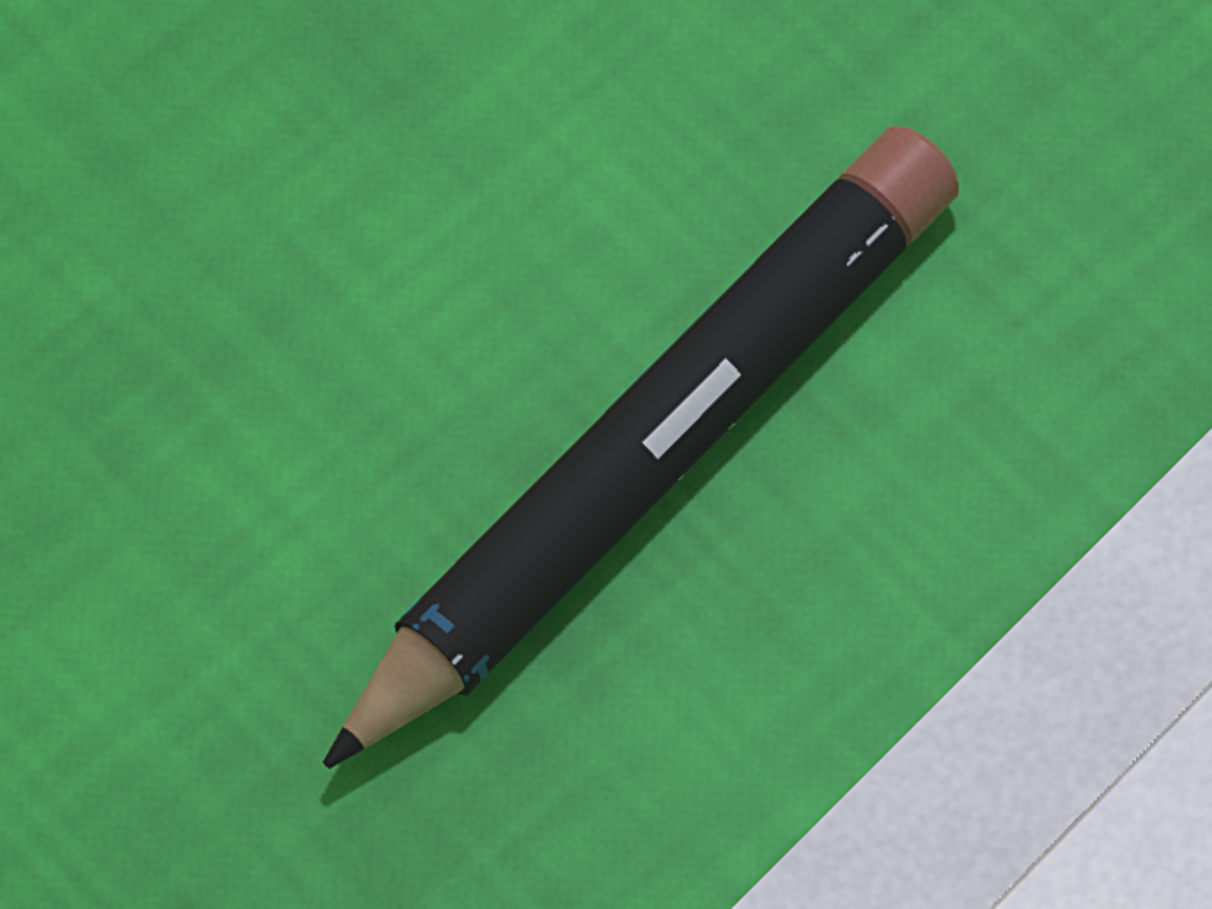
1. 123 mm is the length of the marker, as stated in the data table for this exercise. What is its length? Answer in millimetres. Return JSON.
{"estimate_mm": 123}
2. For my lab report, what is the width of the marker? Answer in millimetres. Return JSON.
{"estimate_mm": 14}
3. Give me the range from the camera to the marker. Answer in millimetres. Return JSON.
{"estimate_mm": 793}
